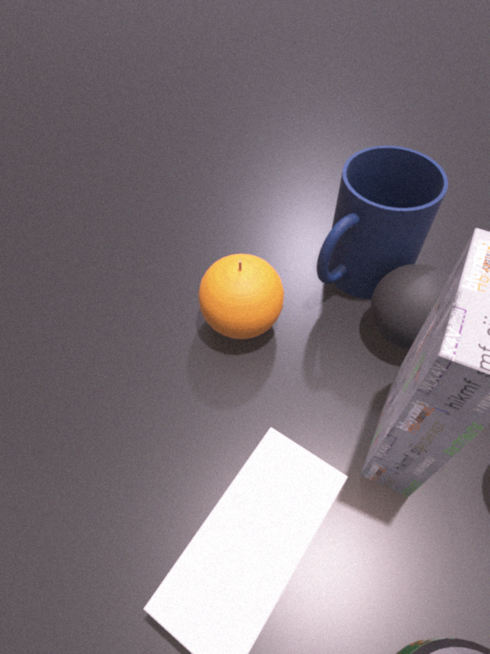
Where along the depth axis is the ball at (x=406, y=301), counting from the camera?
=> 34.4 centimeters.
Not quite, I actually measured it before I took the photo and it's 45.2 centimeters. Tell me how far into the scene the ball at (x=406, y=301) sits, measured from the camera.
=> 45.2 centimeters.
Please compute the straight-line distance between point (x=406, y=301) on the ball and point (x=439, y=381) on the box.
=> 19.9 centimeters.
